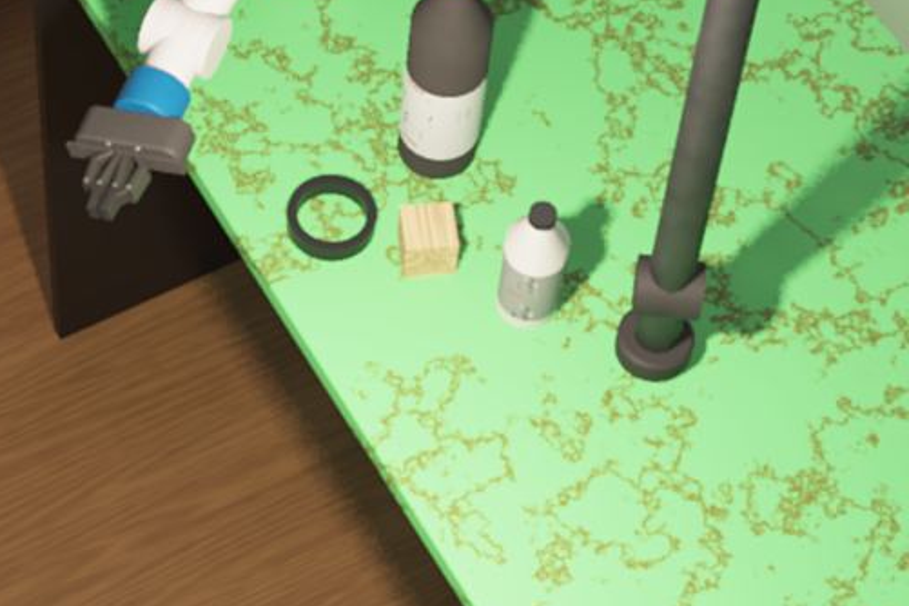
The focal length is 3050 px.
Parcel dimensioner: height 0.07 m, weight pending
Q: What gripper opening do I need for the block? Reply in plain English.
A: Around 0.06 m across.
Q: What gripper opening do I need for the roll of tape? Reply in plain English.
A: Around 0.1 m across.
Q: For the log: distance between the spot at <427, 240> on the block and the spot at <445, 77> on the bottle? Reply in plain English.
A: That's roughly 0.18 m.
